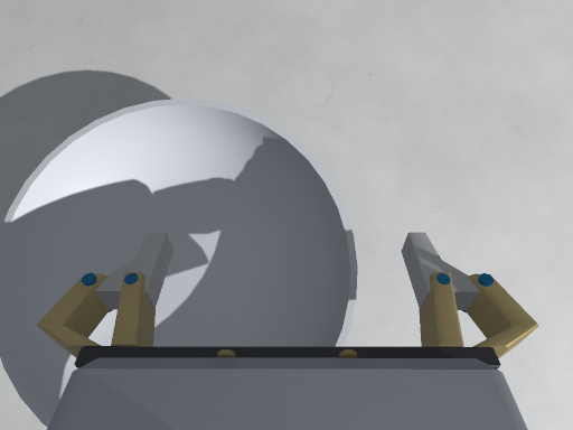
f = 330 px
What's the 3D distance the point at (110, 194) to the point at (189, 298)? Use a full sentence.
The straight-line distance between the point at (110, 194) and the point at (189, 298) is 2.7 in.

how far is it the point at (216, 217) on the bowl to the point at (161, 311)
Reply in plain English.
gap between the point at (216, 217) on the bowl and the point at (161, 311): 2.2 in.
Straight-line distance, the point at (216, 217) on the bowl to the point at (161, 311): 2.2 in.

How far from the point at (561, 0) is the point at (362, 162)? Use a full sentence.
Taking depth into account, the point at (362, 162) and the point at (561, 0) are 6.6 in apart.

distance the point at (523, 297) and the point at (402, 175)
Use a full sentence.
In the real scene, the point at (523, 297) and the point at (402, 175) are separated by 3.6 in, point to point.

